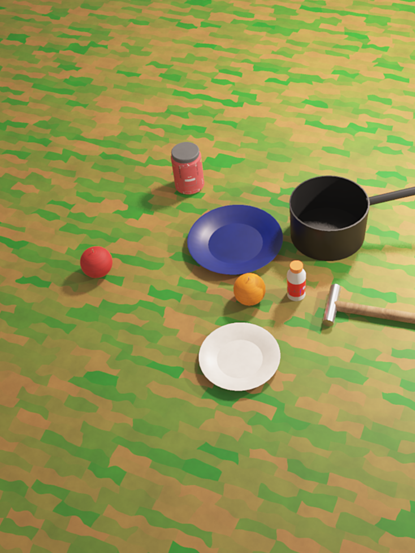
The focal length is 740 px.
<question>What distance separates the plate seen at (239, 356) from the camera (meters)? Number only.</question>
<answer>1.72</answer>
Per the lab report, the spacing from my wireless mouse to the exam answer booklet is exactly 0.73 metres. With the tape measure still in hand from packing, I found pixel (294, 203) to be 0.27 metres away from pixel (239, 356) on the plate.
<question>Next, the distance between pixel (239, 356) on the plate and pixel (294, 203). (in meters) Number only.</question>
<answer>0.27</answer>
